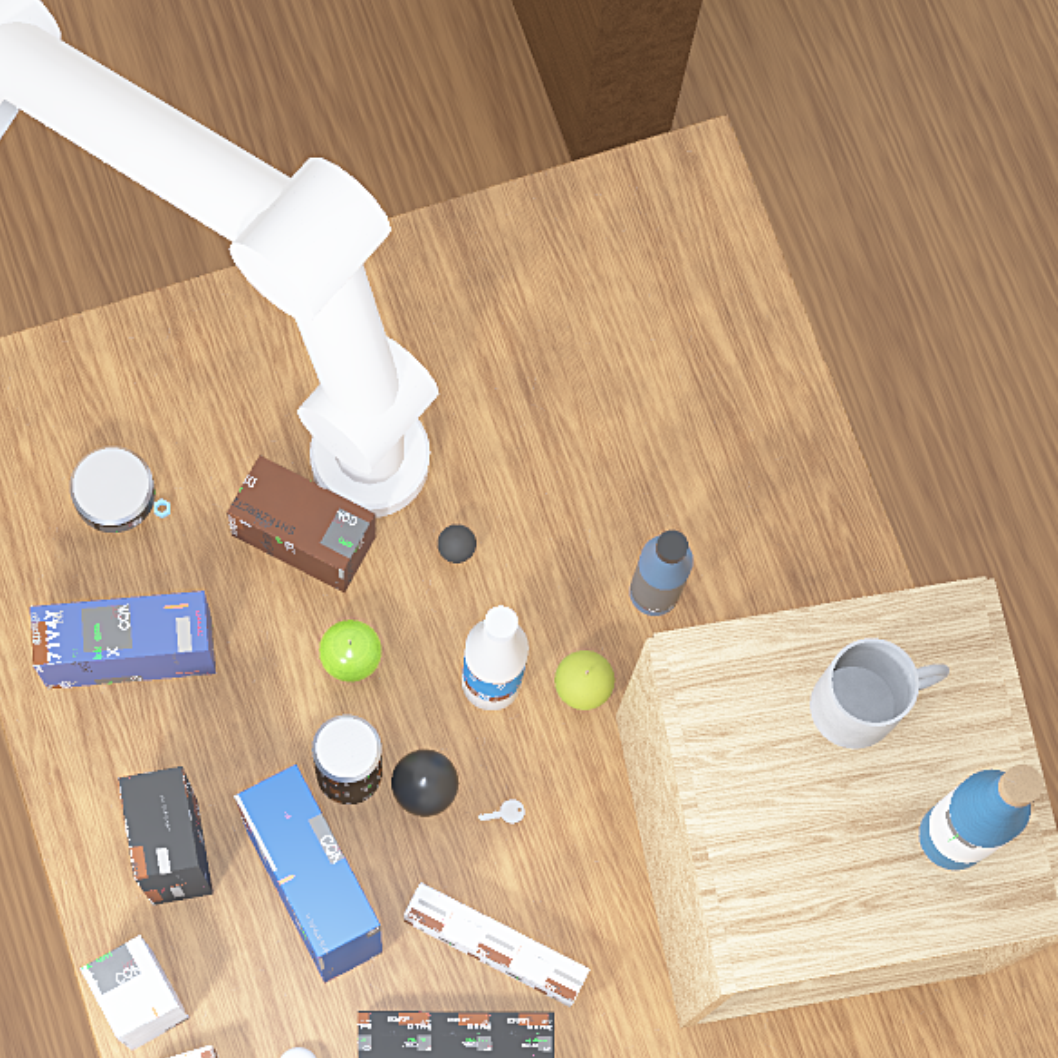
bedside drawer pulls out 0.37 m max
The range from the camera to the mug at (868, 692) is 2.05 m.
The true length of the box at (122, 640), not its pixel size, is 0.17 m.
